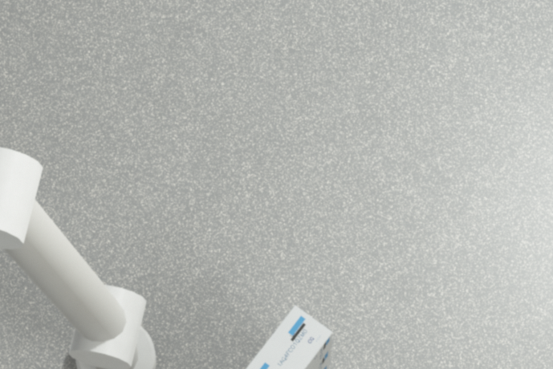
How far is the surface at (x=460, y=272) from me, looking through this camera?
2.8 m

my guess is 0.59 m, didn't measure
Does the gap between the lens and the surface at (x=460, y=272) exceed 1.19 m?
yes

